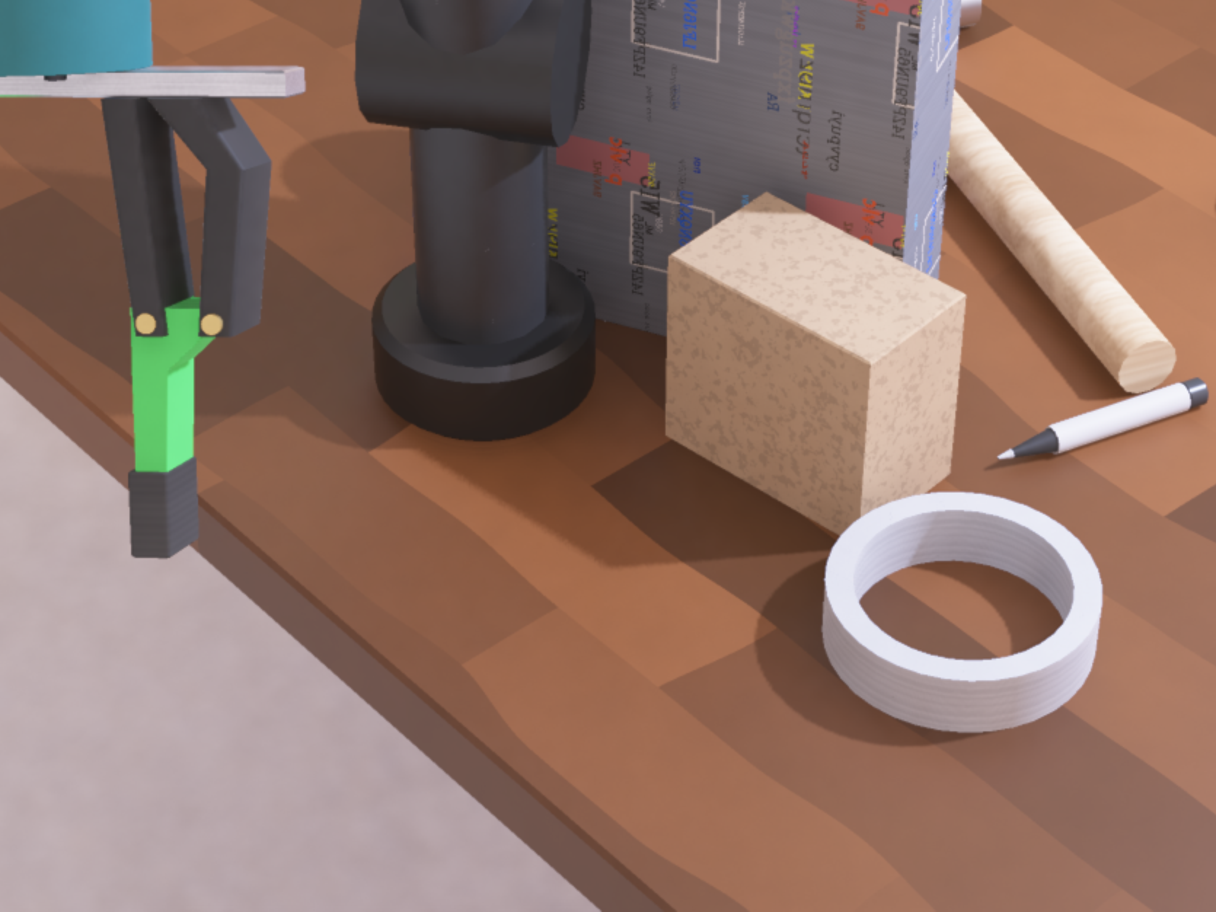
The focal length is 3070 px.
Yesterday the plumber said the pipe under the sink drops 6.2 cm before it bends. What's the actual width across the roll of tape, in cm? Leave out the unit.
9.3
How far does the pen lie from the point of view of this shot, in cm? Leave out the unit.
114.8
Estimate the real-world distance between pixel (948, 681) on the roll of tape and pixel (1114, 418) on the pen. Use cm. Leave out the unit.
17.1
